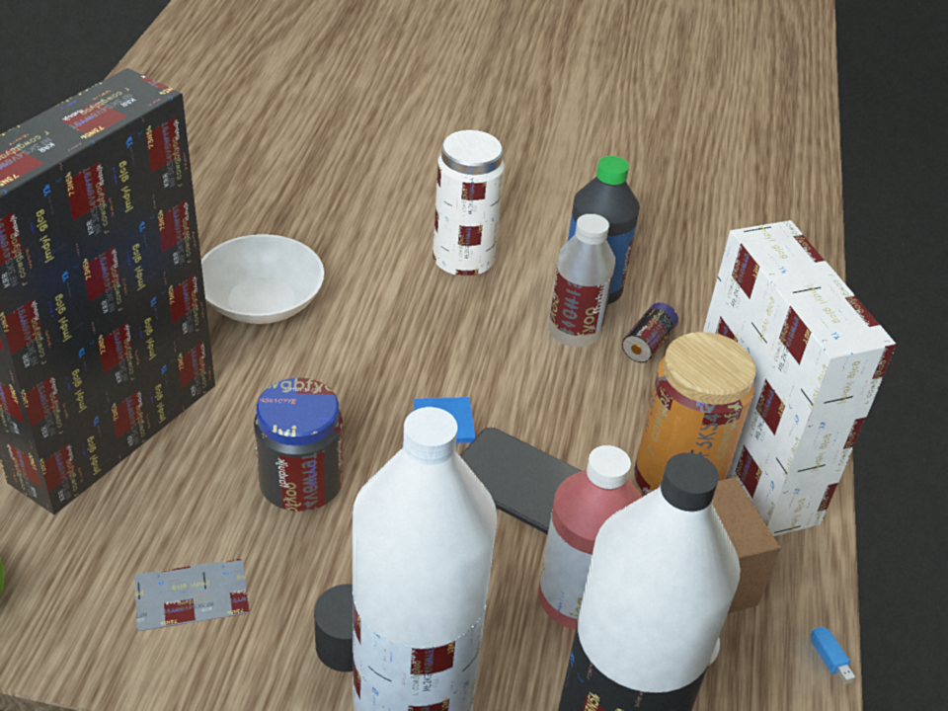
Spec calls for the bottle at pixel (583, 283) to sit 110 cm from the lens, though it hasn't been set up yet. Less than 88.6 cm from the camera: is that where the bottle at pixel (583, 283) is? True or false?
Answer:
false
